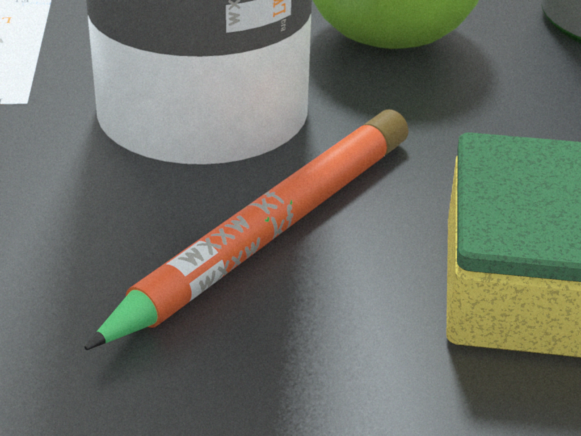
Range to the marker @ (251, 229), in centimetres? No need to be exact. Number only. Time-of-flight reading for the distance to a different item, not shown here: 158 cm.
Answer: 32
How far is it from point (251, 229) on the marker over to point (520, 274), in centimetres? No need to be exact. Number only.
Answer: 8
